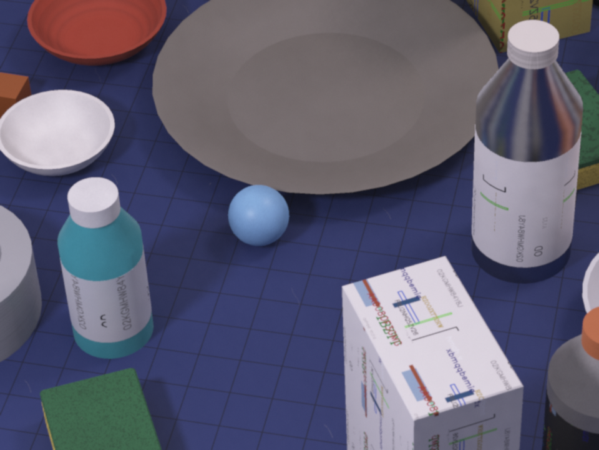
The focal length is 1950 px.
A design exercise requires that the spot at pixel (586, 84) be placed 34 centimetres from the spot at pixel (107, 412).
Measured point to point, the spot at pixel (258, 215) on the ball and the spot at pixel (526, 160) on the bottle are 18.5 centimetres apart.
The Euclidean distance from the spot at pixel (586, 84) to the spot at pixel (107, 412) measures 42.4 centimetres.
